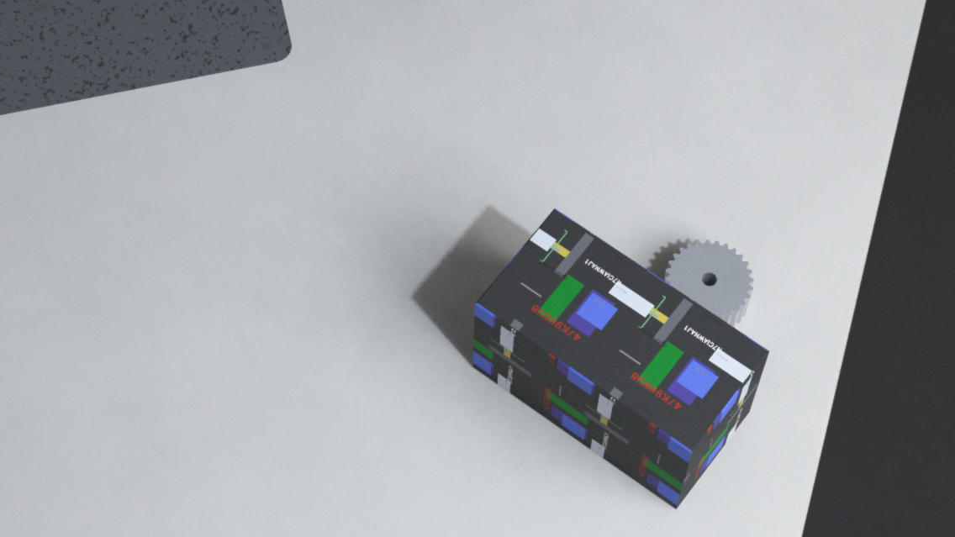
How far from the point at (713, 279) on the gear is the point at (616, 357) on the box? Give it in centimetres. 10.5
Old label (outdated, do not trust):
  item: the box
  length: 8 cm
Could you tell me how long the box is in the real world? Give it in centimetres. 13.4
